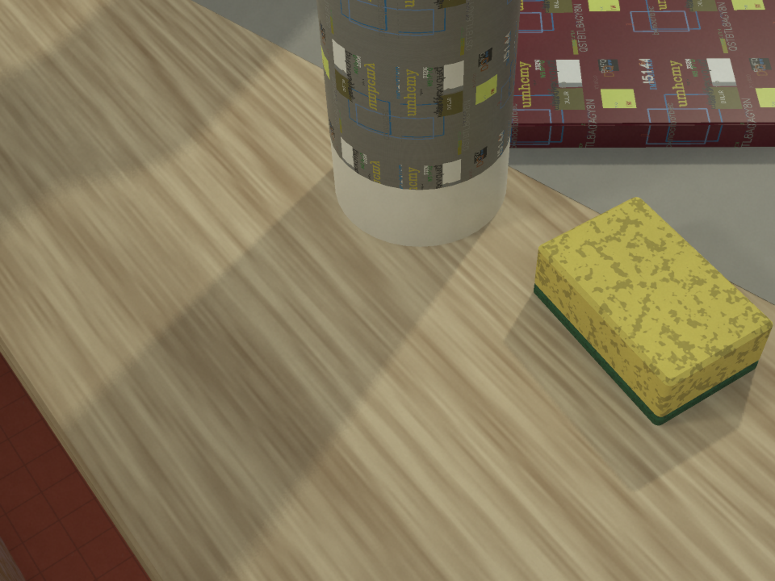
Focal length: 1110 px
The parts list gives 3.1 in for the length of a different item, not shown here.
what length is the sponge 3.7 in
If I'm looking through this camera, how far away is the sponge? 18.5 in
